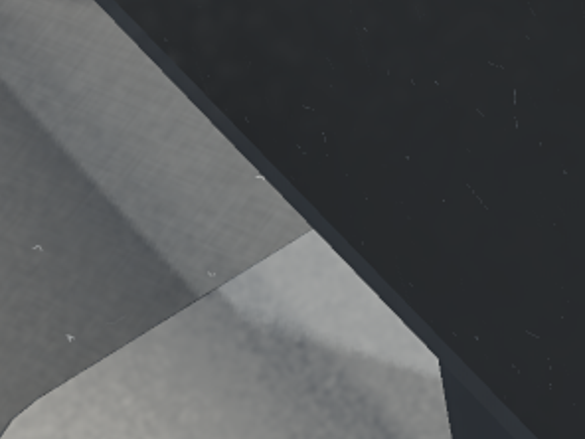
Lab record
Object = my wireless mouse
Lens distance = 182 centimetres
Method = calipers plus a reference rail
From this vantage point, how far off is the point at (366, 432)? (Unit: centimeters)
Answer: About 77.7 cm
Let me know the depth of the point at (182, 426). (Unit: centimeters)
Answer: About 78.6 cm
